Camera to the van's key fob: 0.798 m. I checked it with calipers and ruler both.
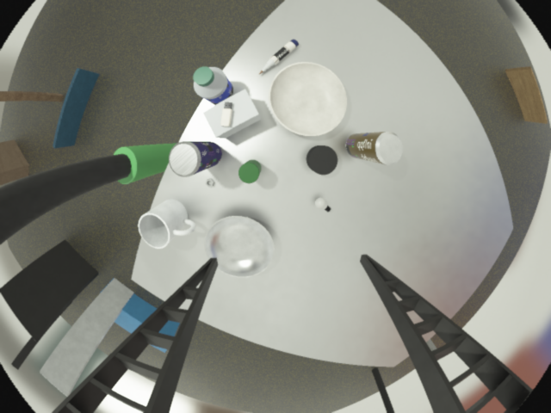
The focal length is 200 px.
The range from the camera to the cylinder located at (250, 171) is 0.325 m.
